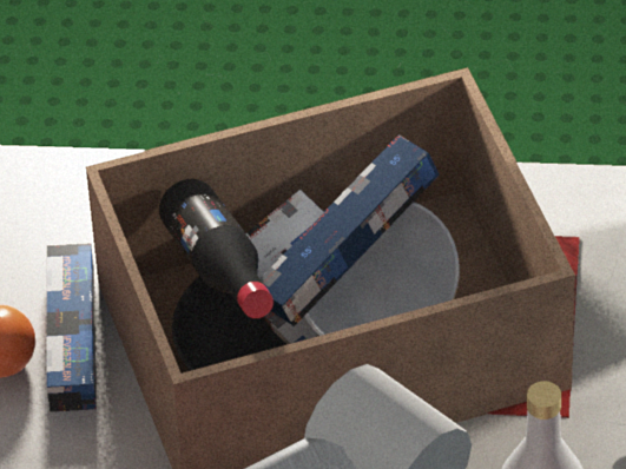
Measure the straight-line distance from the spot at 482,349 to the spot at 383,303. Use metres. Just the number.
0.12
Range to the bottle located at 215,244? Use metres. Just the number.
3.58
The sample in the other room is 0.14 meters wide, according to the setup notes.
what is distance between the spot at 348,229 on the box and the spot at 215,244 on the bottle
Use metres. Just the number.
0.13
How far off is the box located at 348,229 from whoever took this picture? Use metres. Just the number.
3.58
